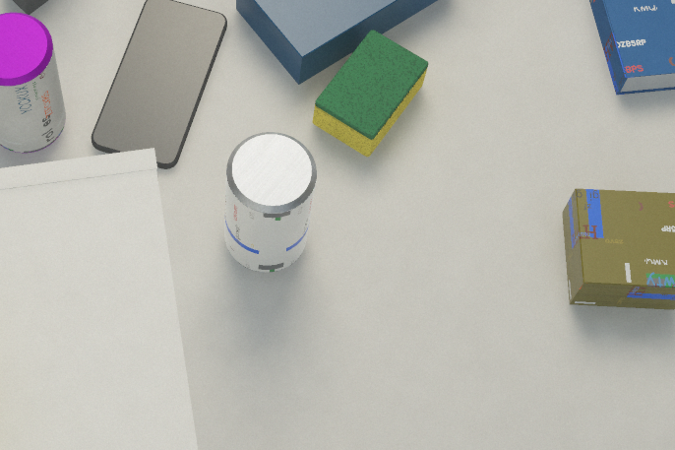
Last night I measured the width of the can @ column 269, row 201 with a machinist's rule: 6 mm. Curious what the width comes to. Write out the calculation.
6 mm can't be right, so I'll go by the picture.
Depth ≈ 101.1 cm
Opposite edges: (226, 200), (312, 204)
Span in pixels = √((312 − 226)² + (204 − 200)²) = 86 px
Focal length ≈ 1390 px
True span = depth × span in pixels / focal length = 101.1 × 86 / 1390 = 6.3 cm
